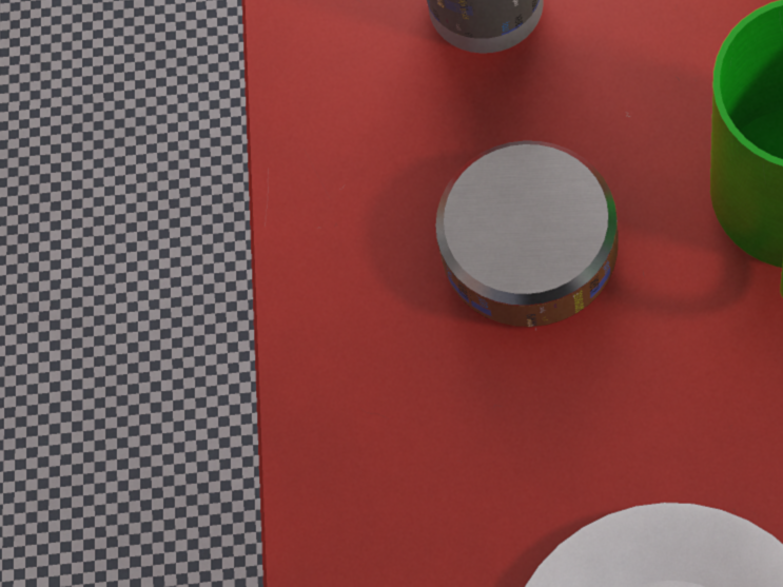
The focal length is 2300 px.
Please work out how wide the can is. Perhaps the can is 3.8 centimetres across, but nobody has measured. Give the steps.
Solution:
Distance: about 107.2 cm
Edge pixels: (439, 245), (616, 222)
Span in the image = sqrt((616 - 439)^2 + (245 - 222)^2) = 178 px
True span = distance * span in the image / focal length = 107.2 * 178 / 2300 = 8.3 cm
